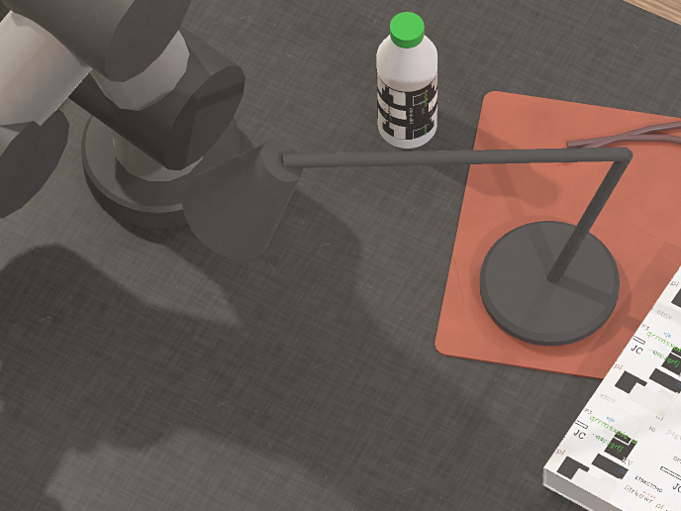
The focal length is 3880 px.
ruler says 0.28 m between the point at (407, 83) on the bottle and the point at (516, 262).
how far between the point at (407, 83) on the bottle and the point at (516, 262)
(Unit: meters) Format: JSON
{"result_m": 0.28}
